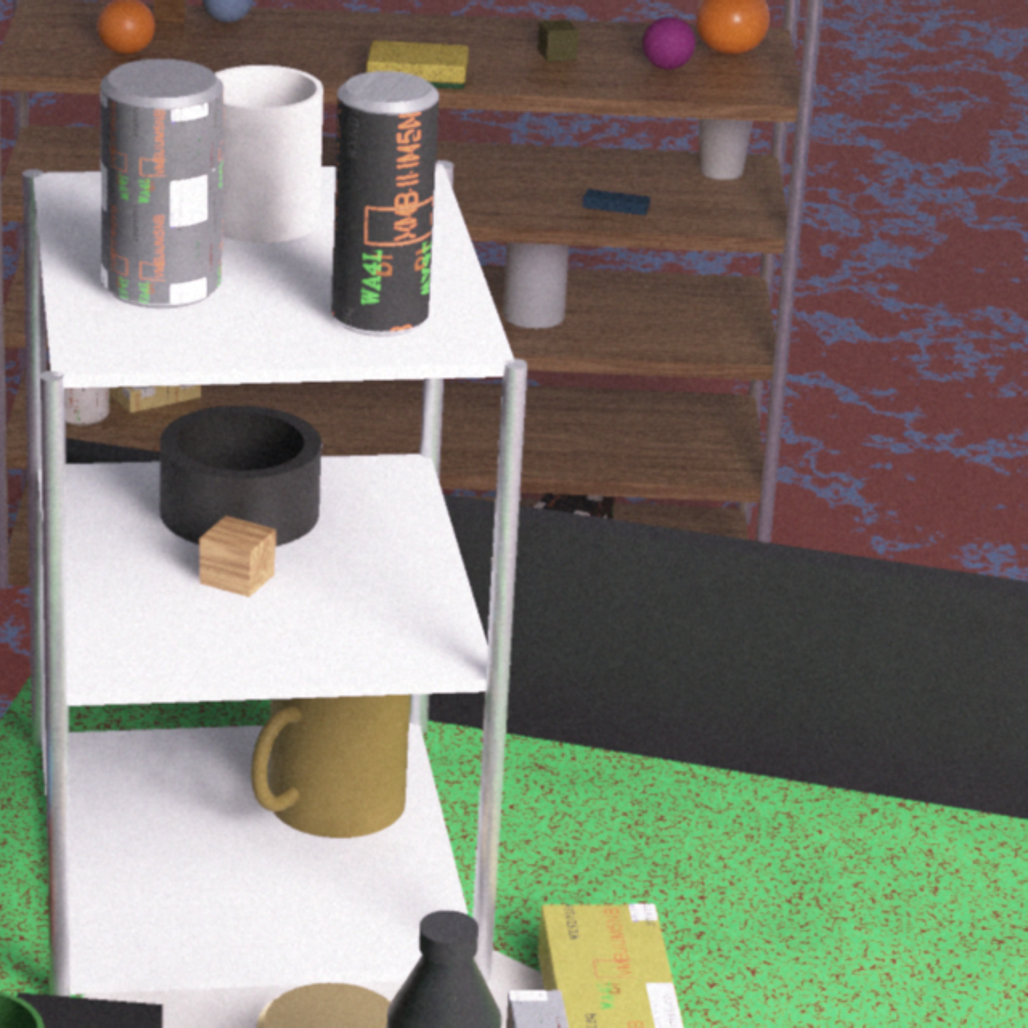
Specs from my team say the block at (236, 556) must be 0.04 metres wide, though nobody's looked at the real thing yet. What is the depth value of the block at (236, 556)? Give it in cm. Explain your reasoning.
Real size: about 4.4 cm
Endpoints: (200, 547), (273, 566)
Size in pixels = sqrt((273 - 200)^2 + (566 - 547)^2) = 75 px
Focal length: about 3490 px
Depth = focal length * real size / size in pixels = 3490 * 4.4 / 75 = 204.7 cm
